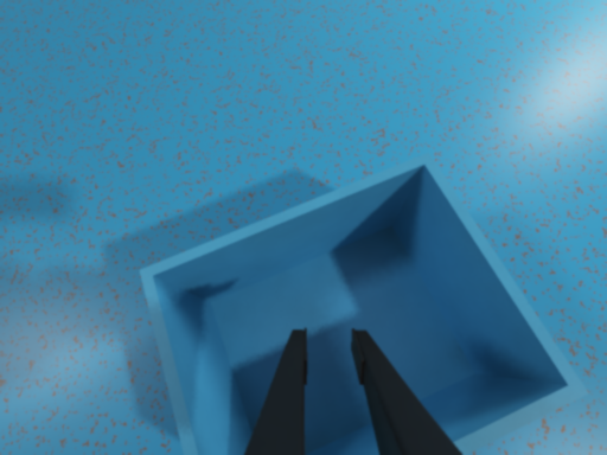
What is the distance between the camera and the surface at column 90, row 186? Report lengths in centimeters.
Close to 26.6 cm.
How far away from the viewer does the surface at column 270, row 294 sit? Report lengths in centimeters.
The depth is 22.4 cm.
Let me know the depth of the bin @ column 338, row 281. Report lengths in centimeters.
It's 22.5 cm away.
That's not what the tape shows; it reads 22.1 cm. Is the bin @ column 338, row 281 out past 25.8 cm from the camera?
nope
